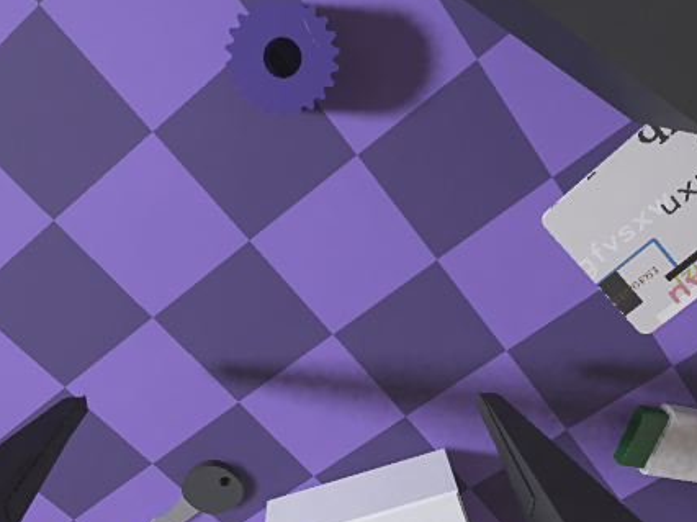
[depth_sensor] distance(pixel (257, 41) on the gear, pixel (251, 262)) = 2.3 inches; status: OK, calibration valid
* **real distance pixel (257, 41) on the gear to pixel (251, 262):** 2.3 inches
